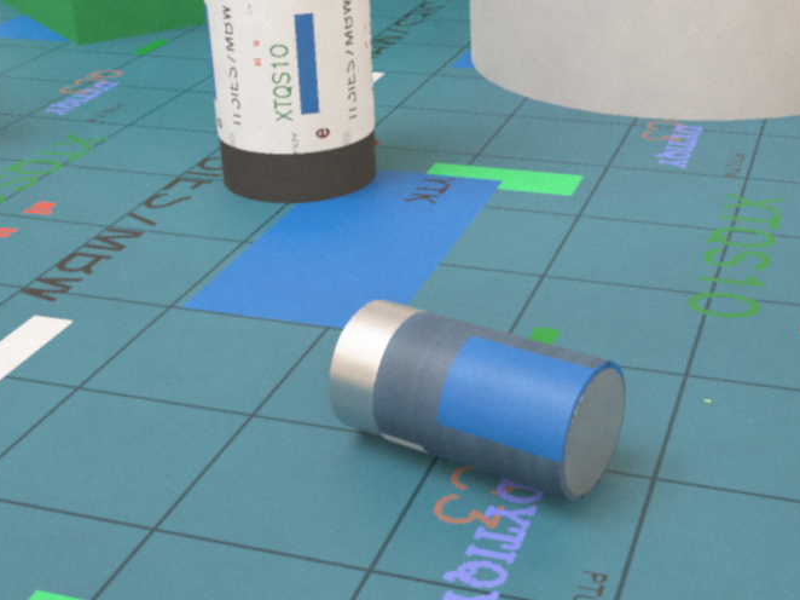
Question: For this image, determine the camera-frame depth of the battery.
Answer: 224 mm.

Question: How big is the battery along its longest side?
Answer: 55 mm.

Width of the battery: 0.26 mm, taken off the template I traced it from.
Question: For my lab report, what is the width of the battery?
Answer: 0.26 mm can't be right. It looks like about 25 mm.

